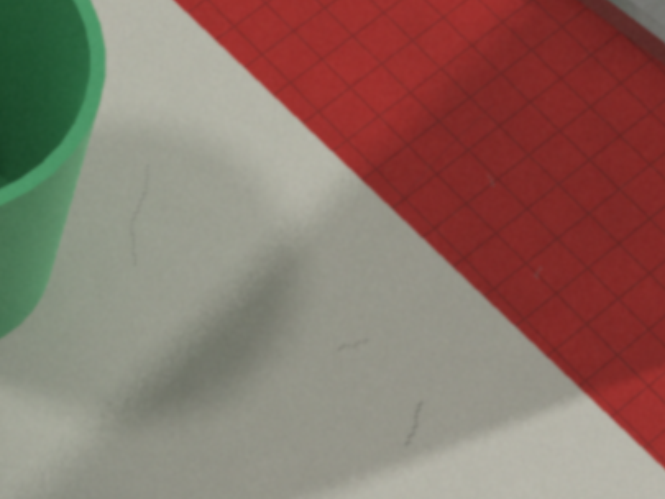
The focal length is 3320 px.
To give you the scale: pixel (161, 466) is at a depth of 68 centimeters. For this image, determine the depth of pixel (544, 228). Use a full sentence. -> The range from the camera to pixel (544, 228) is 71.1 centimeters.
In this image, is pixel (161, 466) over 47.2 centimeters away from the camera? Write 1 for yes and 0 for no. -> 1
